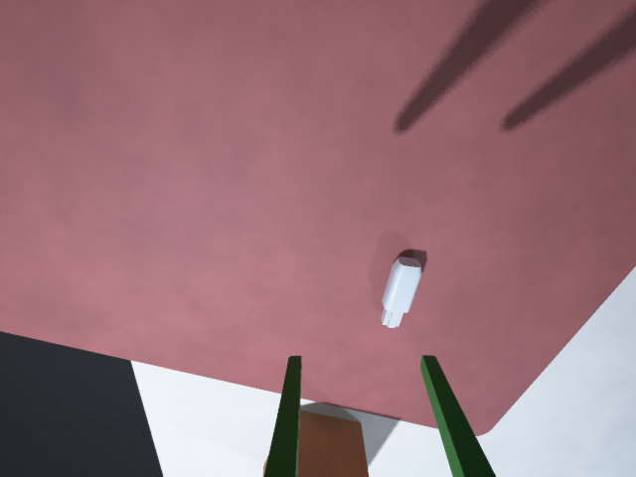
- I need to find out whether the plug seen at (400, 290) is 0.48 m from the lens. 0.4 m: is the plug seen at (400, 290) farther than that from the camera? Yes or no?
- no
